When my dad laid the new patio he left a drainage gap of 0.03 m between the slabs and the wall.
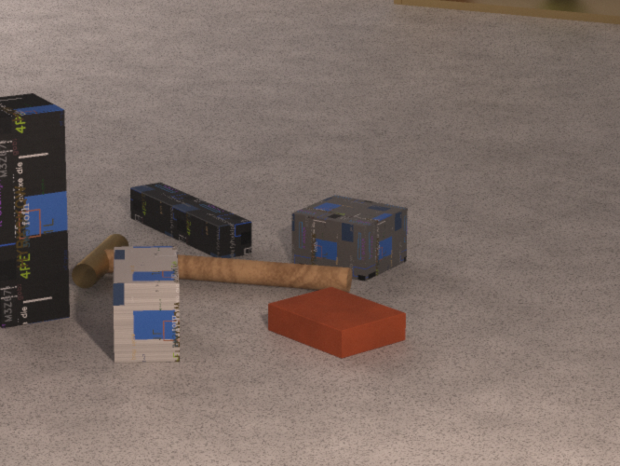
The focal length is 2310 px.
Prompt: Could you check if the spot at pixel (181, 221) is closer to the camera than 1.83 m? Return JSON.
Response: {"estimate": false}

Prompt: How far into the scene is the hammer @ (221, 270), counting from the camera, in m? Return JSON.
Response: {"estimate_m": 2.36}

